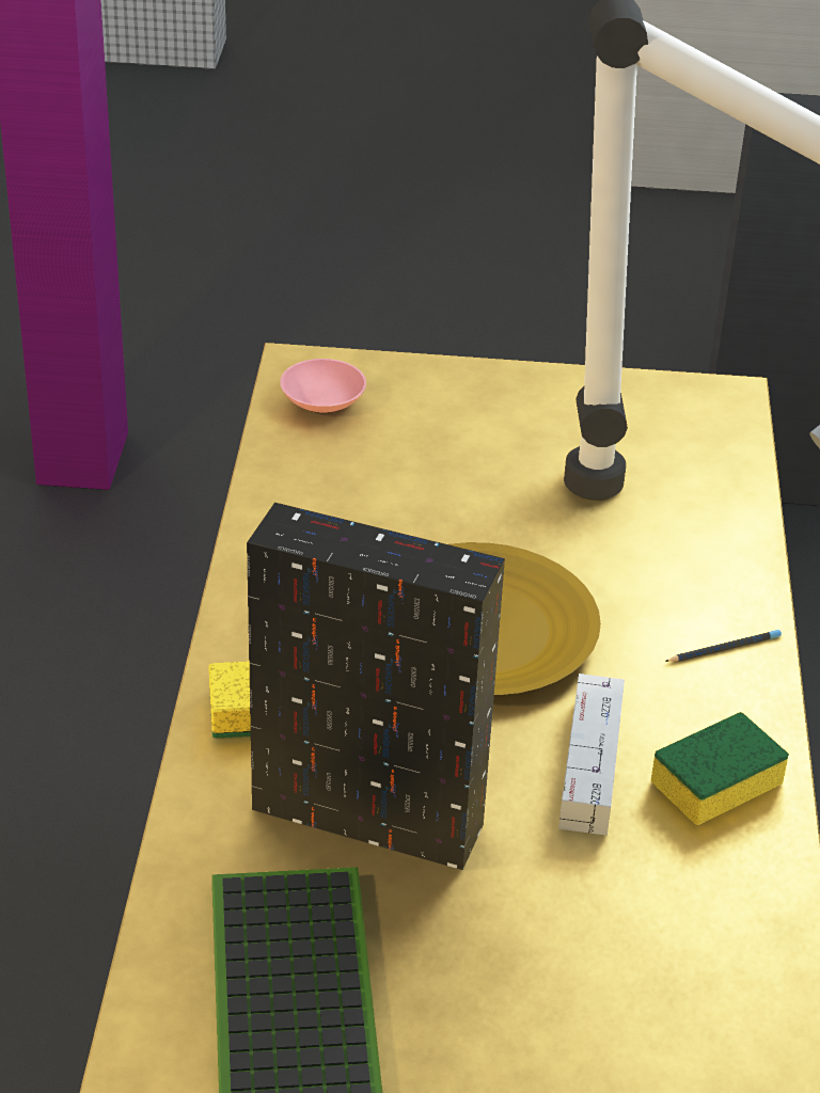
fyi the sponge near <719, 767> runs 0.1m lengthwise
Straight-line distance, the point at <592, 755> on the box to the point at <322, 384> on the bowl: 0.61m.
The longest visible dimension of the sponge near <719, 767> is 0.1m.
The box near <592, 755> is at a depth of 1.62m.
